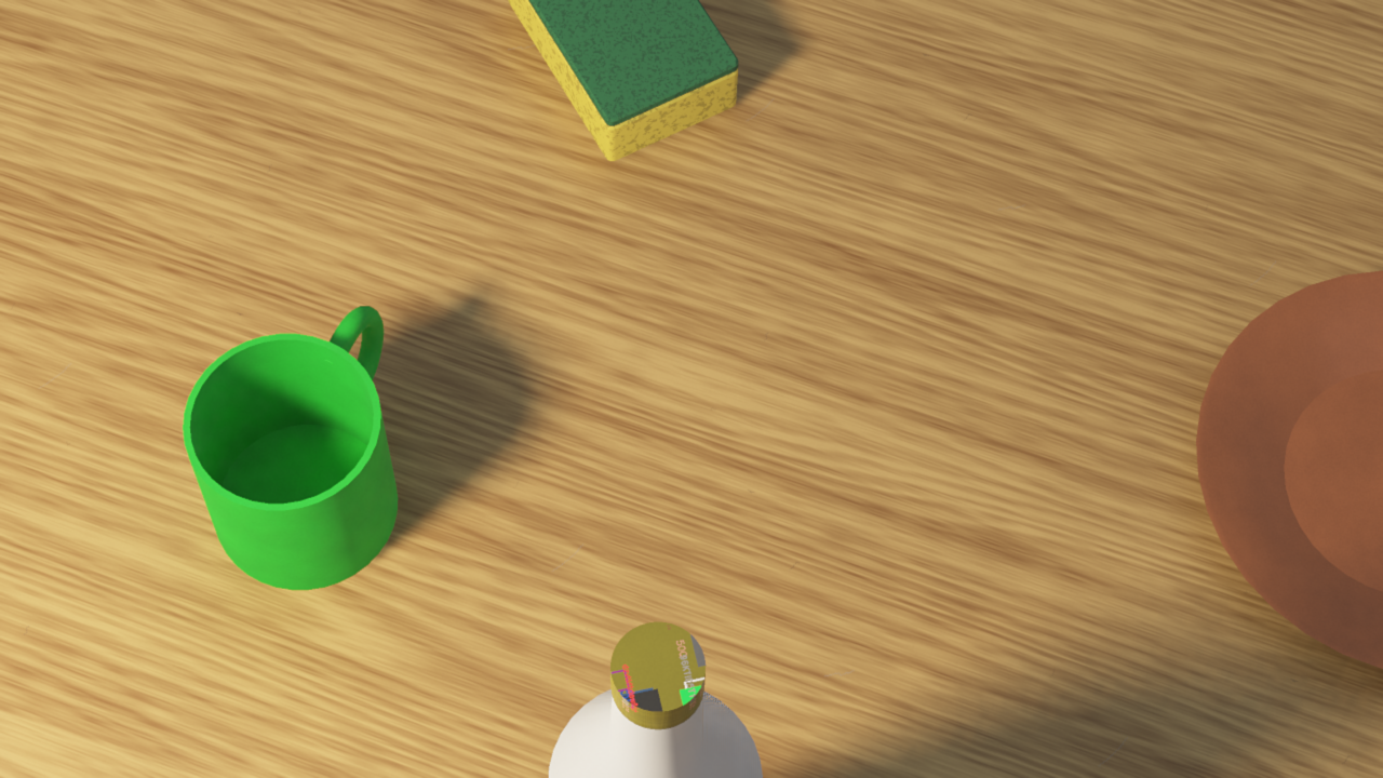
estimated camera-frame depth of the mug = 1.168 meters
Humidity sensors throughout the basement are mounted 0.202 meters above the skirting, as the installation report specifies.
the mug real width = 0.086 meters
